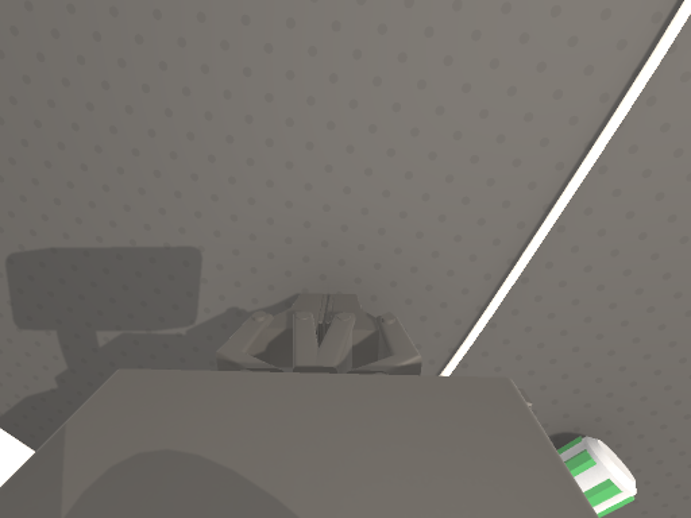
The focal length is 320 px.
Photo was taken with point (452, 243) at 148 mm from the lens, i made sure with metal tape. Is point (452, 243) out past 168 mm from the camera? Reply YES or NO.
NO

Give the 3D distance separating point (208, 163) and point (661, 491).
about 311 mm

